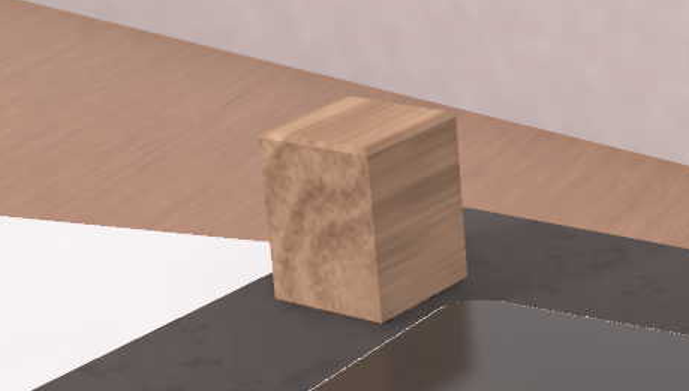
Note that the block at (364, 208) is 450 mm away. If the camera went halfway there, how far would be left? 225 mm
